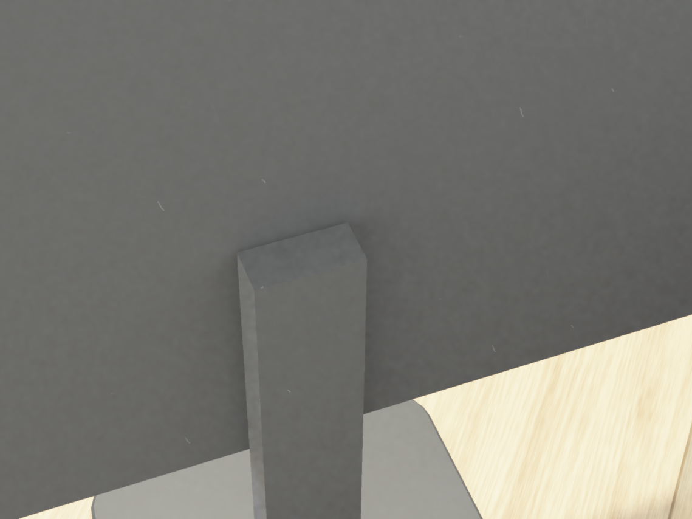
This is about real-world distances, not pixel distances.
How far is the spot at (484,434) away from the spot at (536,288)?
~193 mm
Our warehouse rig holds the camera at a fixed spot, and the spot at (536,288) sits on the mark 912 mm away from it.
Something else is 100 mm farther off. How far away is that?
1012 mm
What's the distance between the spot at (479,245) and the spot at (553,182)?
~52 mm
